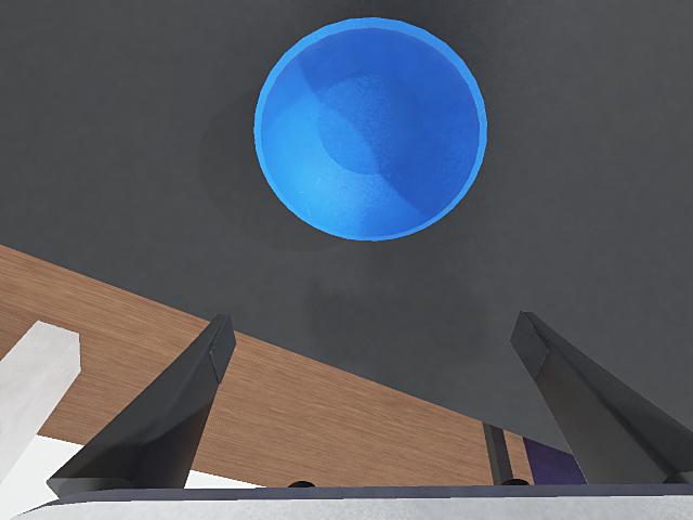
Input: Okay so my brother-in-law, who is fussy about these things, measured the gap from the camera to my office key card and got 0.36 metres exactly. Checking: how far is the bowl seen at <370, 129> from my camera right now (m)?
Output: ~0.176 m
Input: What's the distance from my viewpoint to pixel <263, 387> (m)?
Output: ~1.902 m
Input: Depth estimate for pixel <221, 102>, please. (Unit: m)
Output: ~0.178 m
